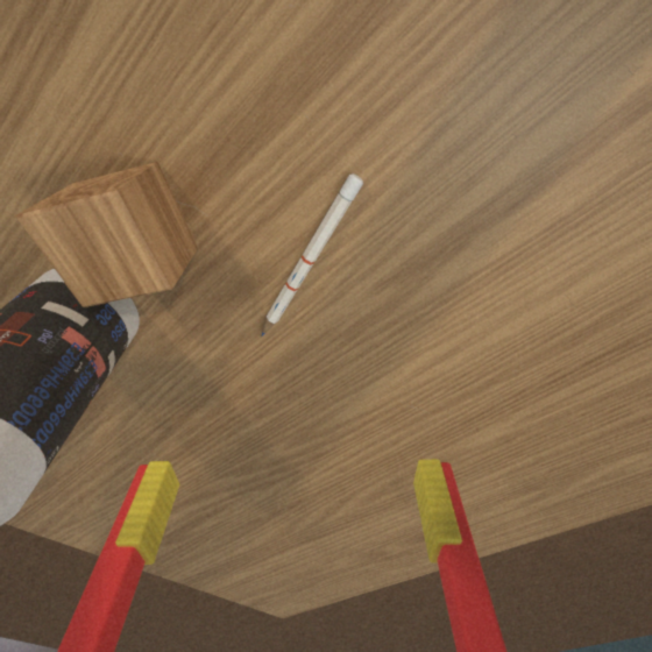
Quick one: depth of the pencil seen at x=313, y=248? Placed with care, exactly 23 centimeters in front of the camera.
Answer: Based on your figure, 23 centimeters.
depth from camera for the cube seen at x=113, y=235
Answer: 17.8 centimeters from the camera.
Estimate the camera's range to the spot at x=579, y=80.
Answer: It's 18.4 centimeters away.
